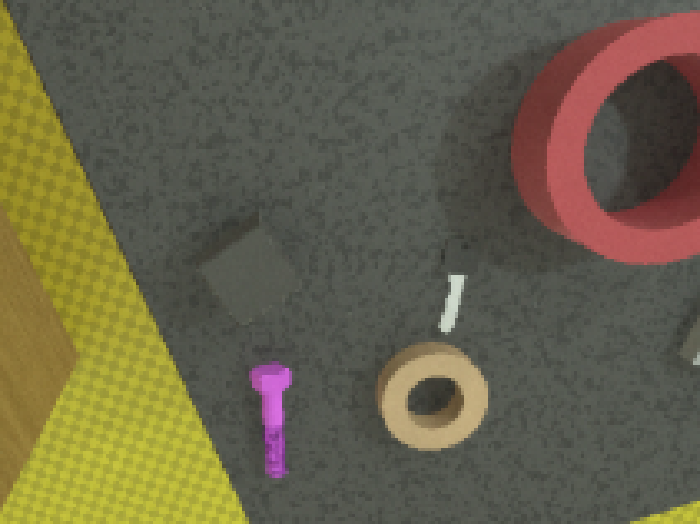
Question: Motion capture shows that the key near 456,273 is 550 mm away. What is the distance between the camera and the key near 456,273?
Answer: 550 mm

